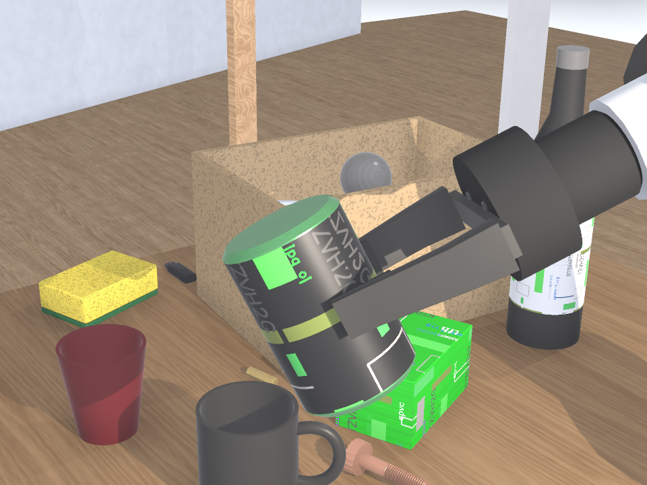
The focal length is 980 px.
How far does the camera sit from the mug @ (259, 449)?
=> 70.8 centimetres.
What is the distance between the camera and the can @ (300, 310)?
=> 52.9 centimetres.
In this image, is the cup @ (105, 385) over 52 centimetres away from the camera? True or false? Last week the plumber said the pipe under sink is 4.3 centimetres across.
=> True.
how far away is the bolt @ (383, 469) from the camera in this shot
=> 77.9 centimetres.
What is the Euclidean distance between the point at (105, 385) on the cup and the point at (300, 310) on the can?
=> 33.2 centimetres.
